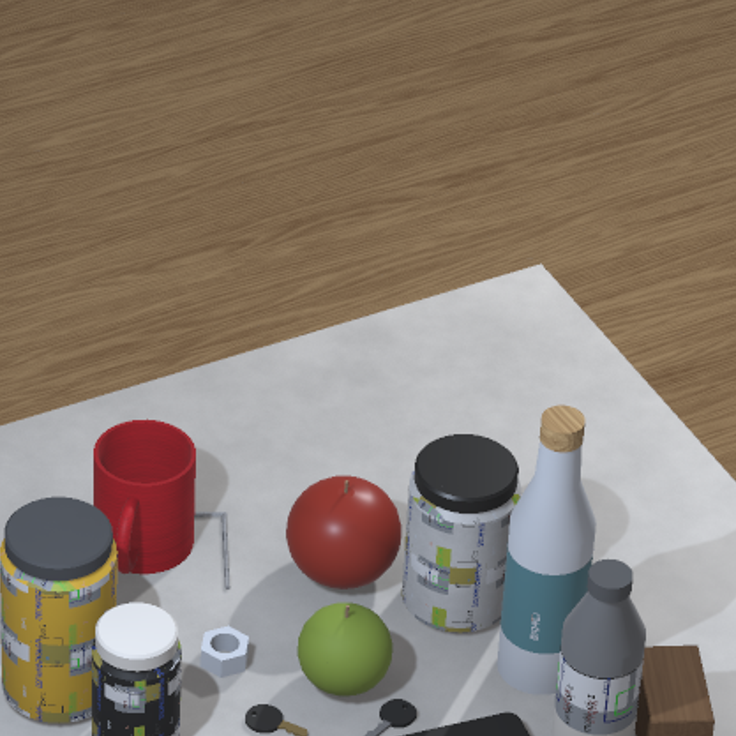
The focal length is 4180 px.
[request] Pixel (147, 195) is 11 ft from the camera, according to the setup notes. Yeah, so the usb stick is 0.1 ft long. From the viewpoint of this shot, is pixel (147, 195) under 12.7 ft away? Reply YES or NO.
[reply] YES
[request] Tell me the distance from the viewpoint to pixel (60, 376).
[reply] The camera is 10.4 ft from pixel (60, 376).
